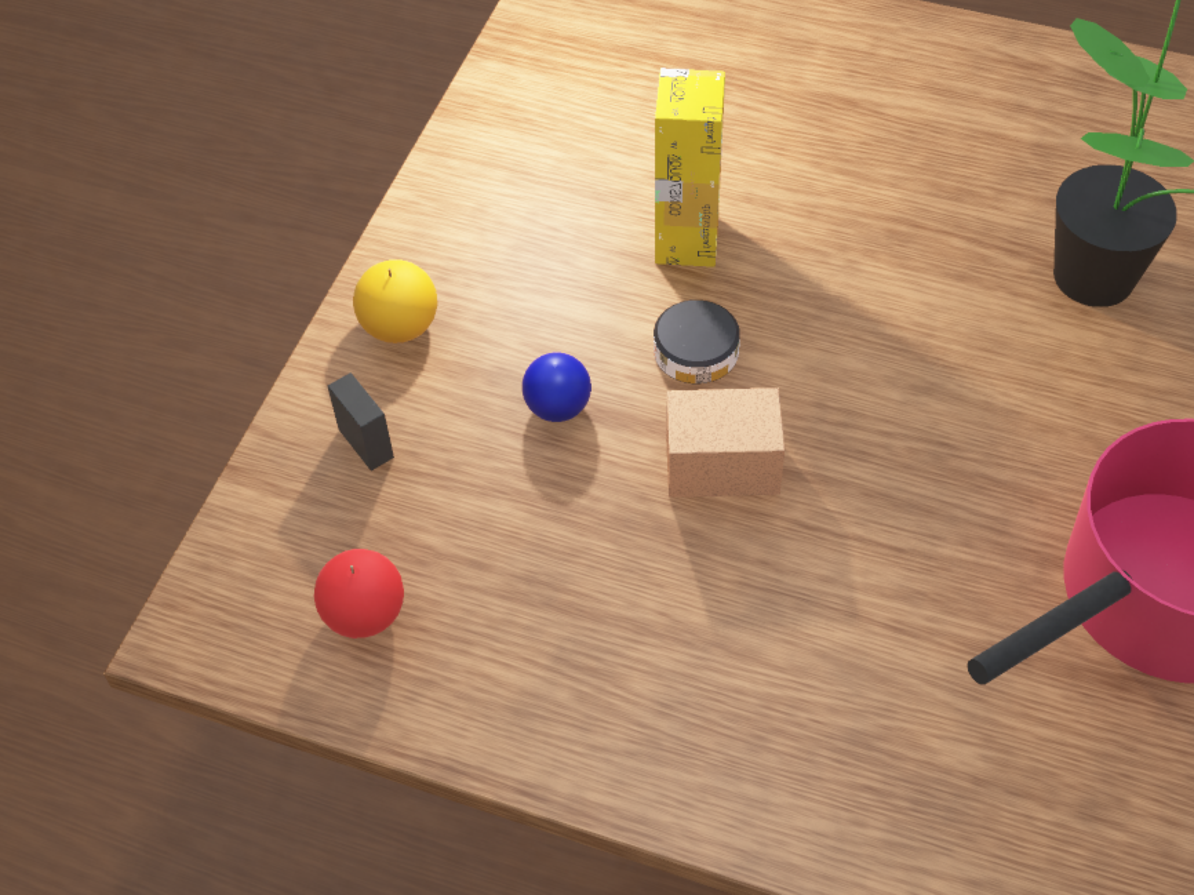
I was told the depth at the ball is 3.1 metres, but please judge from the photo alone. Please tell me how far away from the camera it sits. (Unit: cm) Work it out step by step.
Actual size ≈ 6.5 cm
Opposite edges: (521, 387), (590, 387)
Apparent size = 590 - 521 = 69 px
Focal length ≈ 1650 px
Distance = focal length * actual size / apparent size = 1650 * 6.5 / 69 = 155.4 cm
